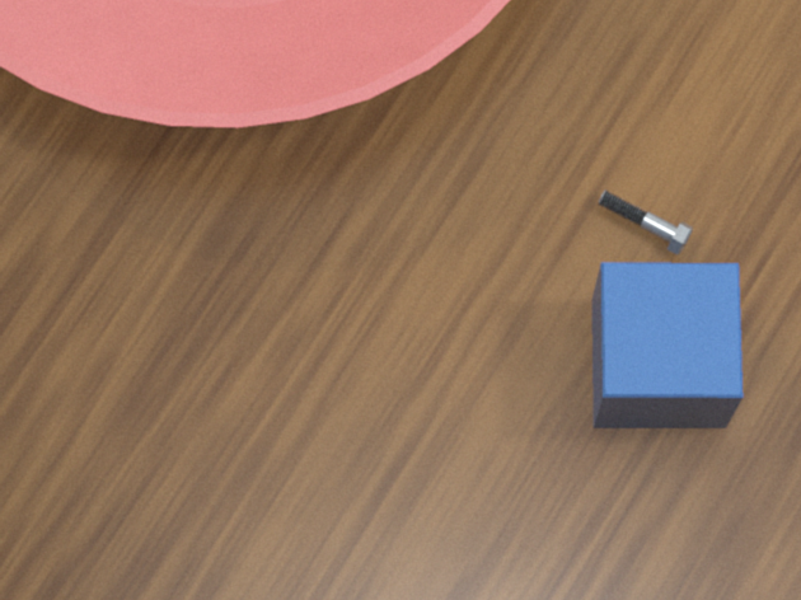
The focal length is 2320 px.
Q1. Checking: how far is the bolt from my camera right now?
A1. 498 millimeters

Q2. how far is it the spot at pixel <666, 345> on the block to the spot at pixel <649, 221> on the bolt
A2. 41 millimeters

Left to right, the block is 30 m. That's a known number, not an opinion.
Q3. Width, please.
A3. Roughly 30 millimeters. The 30 m figure must have the wrong number or unit.

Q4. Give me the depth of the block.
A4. 467 millimeters

